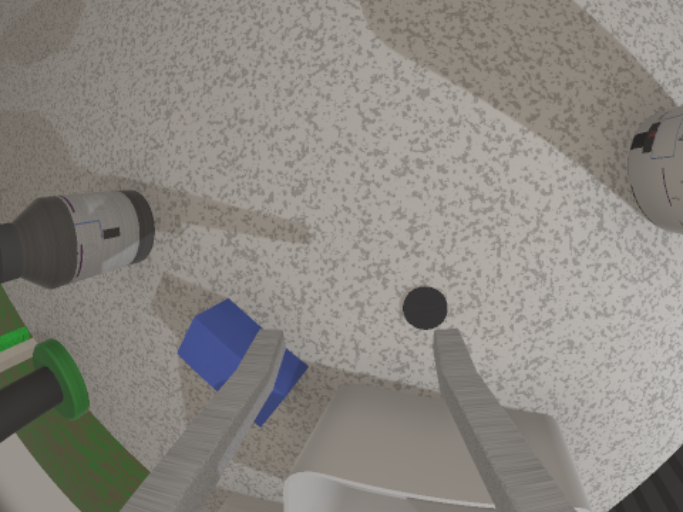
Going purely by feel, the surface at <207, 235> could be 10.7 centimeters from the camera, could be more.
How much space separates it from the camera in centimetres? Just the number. 21.5
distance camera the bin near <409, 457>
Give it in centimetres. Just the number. 14.5
